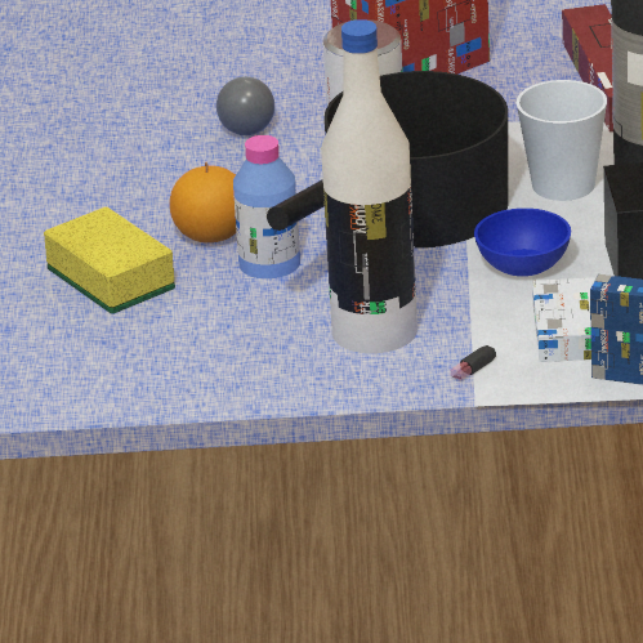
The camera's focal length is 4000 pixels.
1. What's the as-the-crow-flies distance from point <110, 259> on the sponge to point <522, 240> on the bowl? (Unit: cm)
38 cm
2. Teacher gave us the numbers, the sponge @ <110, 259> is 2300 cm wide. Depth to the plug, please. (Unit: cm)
346 cm
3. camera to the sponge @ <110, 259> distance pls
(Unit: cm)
358 cm
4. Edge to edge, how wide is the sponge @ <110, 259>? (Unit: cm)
That 2300 cm doesn't fit this picture. I'd estimate 8 cm.
